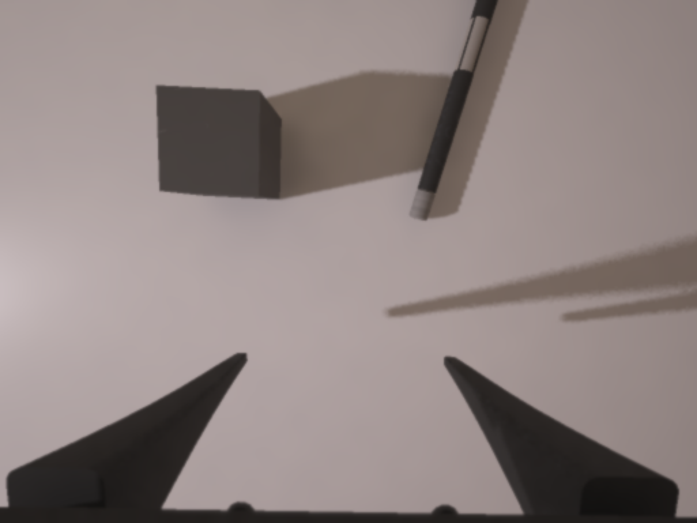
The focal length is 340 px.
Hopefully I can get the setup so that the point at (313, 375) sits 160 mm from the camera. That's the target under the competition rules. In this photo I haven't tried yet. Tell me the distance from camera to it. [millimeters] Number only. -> 183
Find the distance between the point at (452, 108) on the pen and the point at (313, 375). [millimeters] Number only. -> 151
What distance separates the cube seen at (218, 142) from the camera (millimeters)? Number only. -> 128
